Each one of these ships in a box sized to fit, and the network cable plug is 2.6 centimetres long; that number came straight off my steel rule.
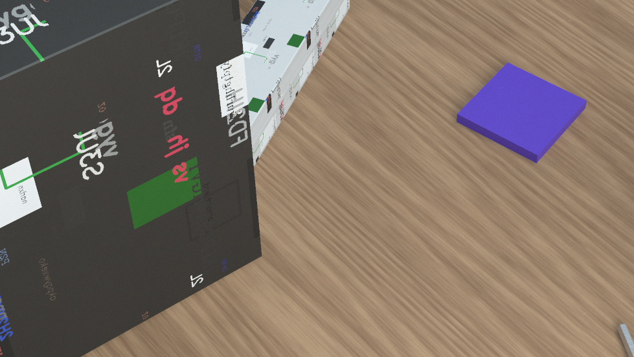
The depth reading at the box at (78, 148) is 61.2 centimetres.
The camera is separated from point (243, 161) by 69.3 centimetres.
